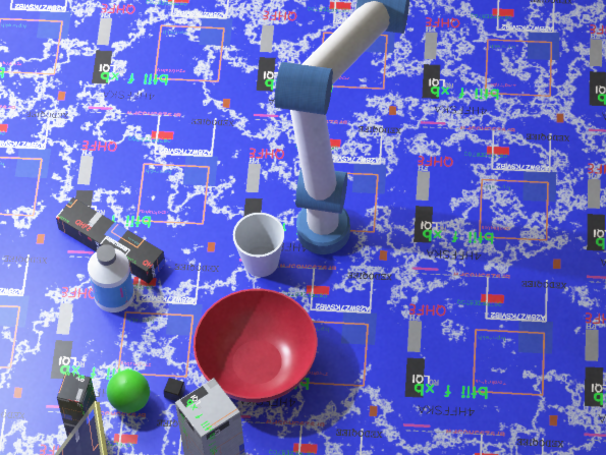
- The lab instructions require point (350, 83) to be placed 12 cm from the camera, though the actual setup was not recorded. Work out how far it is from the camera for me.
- 400 cm
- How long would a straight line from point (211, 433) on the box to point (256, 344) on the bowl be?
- 31 cm
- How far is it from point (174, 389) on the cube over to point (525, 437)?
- 54 cm
